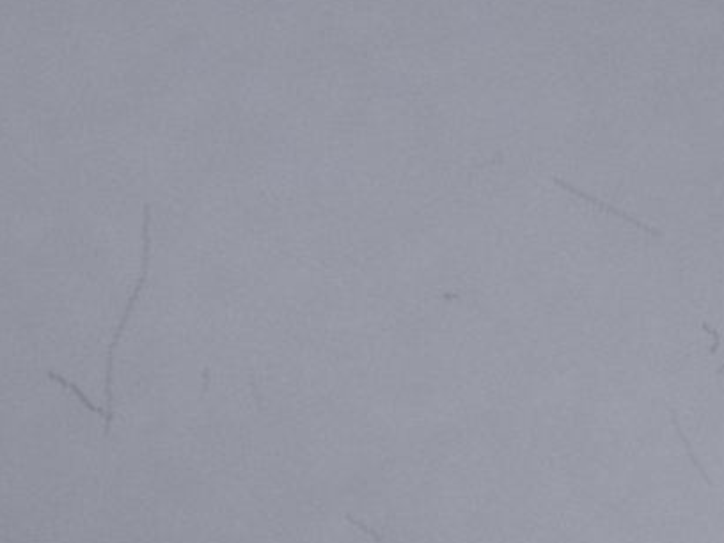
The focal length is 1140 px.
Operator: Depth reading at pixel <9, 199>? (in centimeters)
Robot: I'd estimate 13.8 centimetres.
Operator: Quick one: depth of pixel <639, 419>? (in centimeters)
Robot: 16.5 centimetres.
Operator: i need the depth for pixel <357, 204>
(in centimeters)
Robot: Its depth is about 15.2 centimetres.
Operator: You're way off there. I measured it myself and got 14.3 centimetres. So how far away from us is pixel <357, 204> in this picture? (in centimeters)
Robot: It's 14.3 centimetres away.
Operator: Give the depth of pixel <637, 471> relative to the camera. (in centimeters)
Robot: That's 15.5 centimetres.
